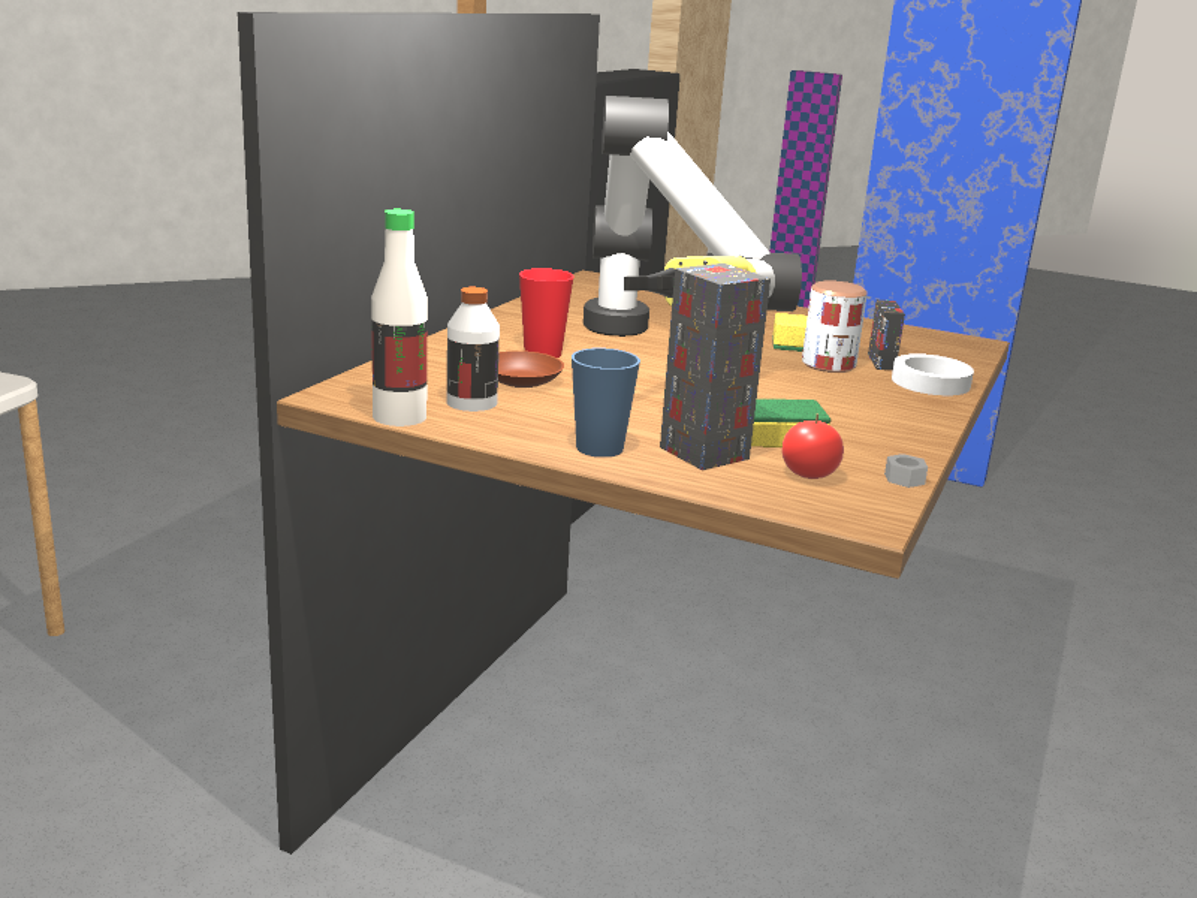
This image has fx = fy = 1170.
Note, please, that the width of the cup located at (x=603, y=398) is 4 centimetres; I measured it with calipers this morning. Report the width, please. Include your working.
Actual span = 4.0 cm, as given
There's nothing to calculate: the width is 4.0 cm.
